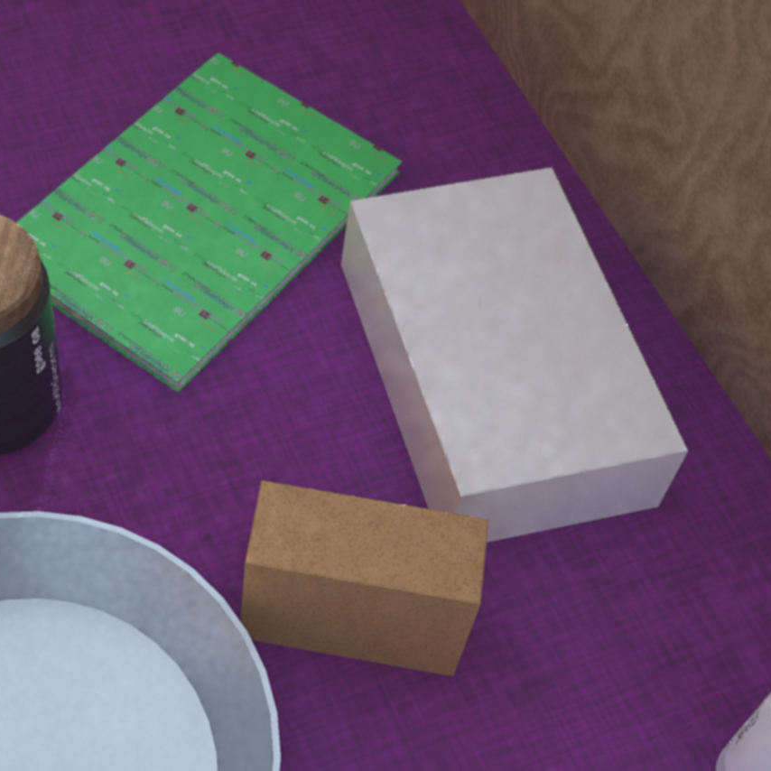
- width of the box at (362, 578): 0.107 meters
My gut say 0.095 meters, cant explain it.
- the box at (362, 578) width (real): 0.107 meters
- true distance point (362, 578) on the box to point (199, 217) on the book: 0.293 meters
